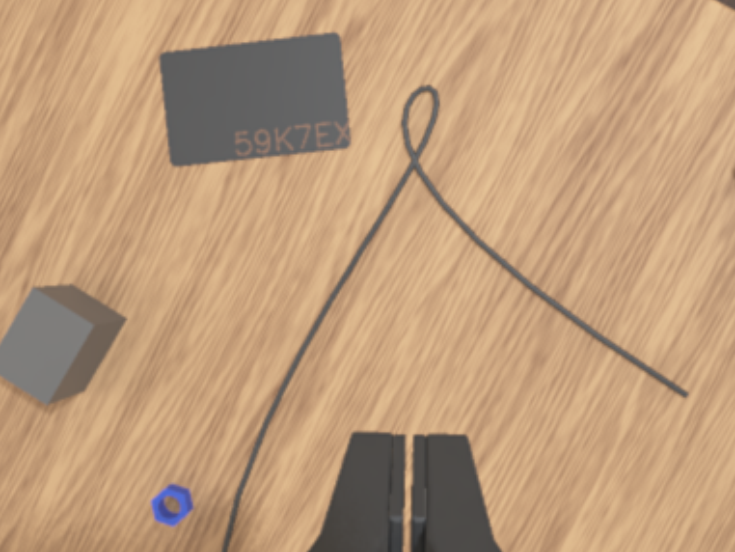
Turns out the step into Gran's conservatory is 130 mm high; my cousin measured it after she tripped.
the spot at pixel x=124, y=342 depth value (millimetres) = 389
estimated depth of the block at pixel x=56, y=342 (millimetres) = 355
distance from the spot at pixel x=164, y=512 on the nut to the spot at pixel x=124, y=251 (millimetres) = 124
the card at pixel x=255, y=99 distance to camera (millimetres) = 379
